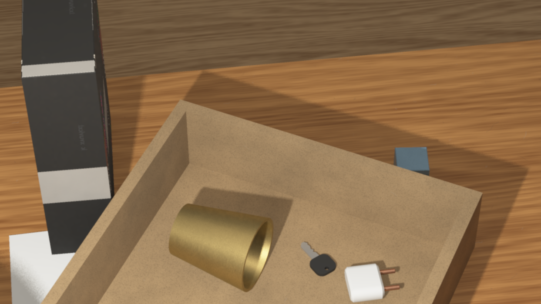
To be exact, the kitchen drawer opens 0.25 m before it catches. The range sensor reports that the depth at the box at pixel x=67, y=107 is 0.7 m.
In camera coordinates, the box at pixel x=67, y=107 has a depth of 0.7 m.
